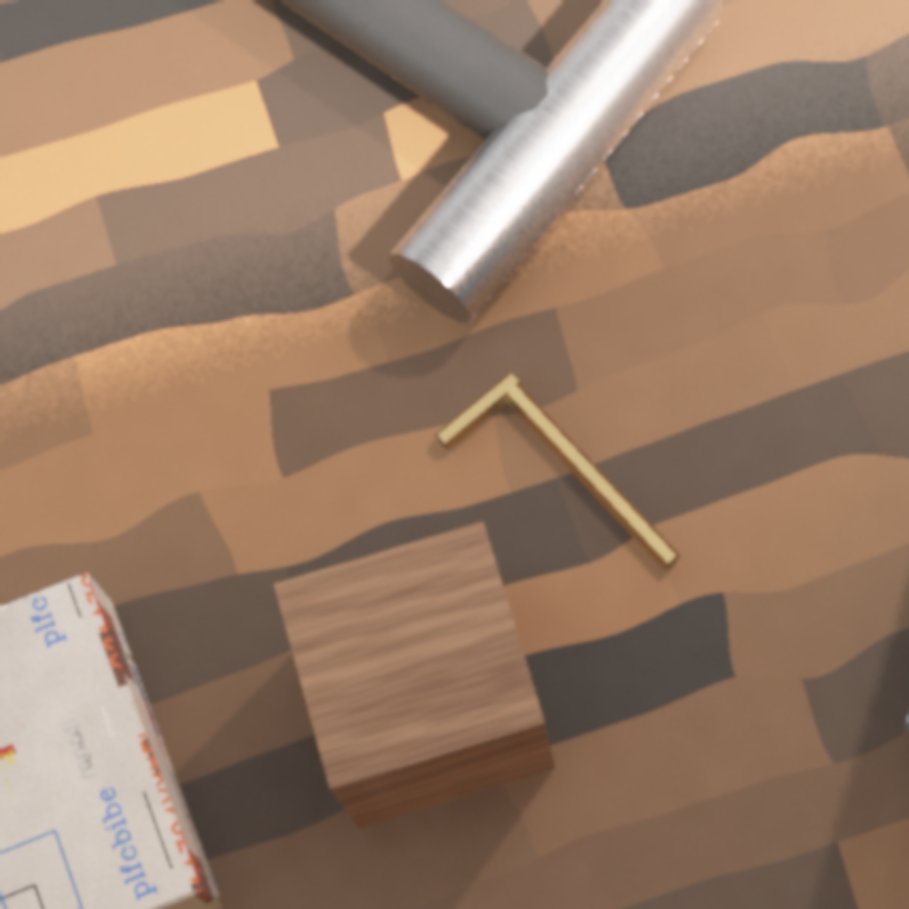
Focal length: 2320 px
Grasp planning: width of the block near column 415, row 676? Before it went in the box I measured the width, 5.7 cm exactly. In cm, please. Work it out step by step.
Real size ≈ 5.7 cm (given)
So the width is 5.7 cm.
